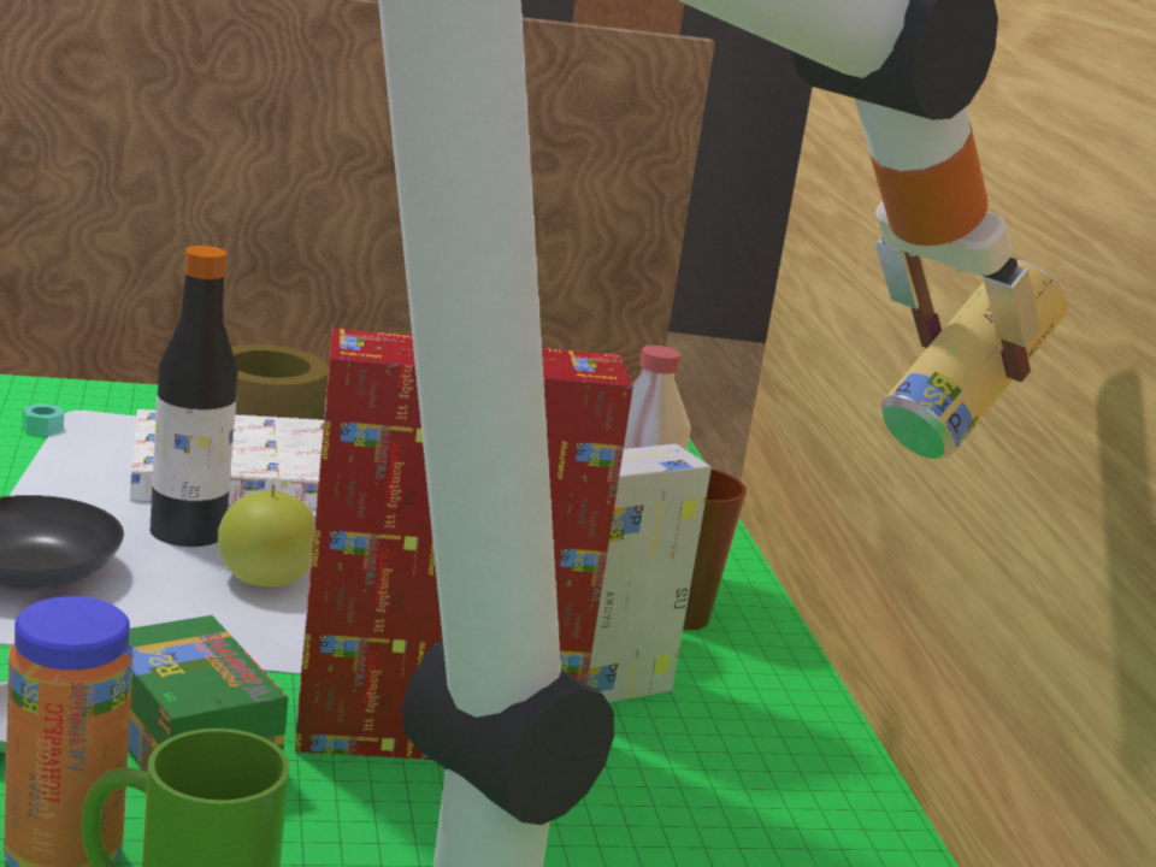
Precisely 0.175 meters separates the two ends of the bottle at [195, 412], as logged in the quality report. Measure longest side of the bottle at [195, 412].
0.175 meters
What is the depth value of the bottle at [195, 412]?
~0.997 meters
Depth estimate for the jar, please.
~0.69 meters
